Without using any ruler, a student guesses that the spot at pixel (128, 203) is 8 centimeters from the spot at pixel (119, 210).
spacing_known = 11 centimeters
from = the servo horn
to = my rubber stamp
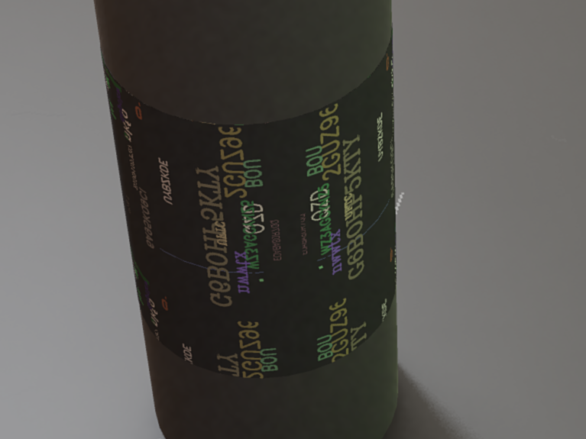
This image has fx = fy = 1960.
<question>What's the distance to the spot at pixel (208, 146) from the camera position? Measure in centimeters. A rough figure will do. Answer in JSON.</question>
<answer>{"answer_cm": 39}</answer>
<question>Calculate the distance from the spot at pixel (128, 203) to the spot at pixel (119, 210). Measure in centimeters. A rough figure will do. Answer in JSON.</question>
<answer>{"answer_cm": 11}</answer>
